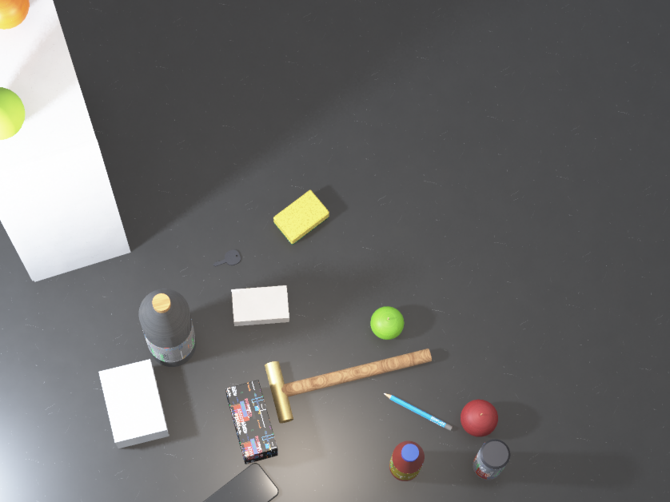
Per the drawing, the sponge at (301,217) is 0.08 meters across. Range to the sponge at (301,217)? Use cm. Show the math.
Actual size = 8.0 cm (given)
Edges: (291, 203), (311, 230)
Size in pixels = √((311 - 291)² + (230 - 203)²) = 34 px
Focal length ≈ 1810 px
Depth = focal length × actual size / size in pixels = 1810 × 8.0 / 34 = 425.9 cm
